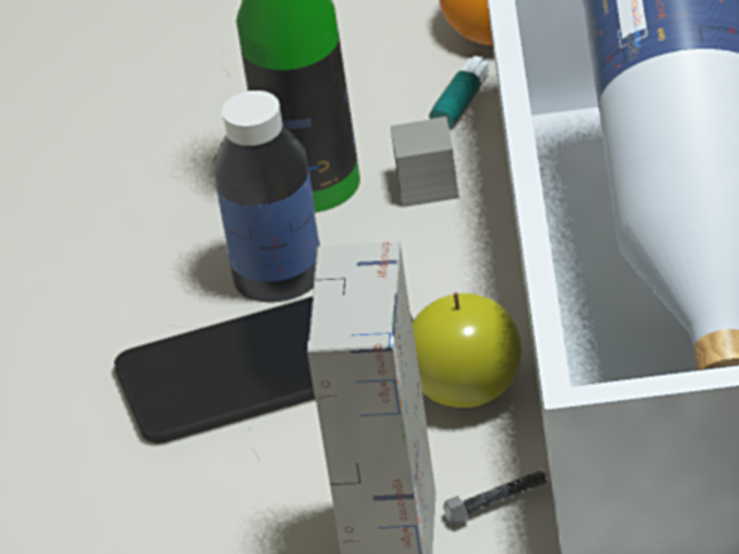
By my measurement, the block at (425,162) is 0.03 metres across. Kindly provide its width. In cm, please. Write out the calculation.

Actual size ≈ 3.0 cm, as given
There's nothing to calculate: the width is 3.0 cm.
